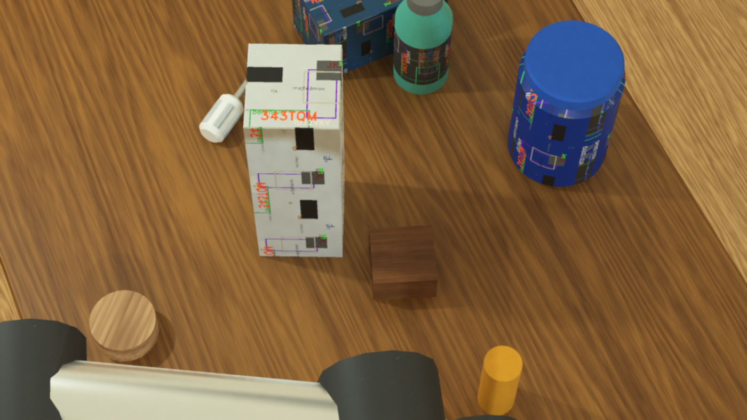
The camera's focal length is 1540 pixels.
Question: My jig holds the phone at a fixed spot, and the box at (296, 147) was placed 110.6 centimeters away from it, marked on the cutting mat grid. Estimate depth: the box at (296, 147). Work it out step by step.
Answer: Depth ≈ 110.6 cm (given)
So the depth is 110.6 cm.
